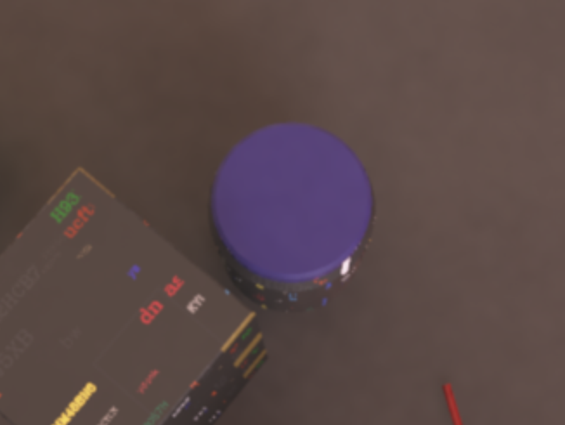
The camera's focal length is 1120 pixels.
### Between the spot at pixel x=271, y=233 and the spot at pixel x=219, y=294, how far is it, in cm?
12.3 cm

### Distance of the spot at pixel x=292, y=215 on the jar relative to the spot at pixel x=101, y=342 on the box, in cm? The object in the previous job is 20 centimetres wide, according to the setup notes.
14.6 cm

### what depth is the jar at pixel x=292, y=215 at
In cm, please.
49 cm

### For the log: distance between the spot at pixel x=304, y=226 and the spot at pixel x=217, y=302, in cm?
12.8 cm

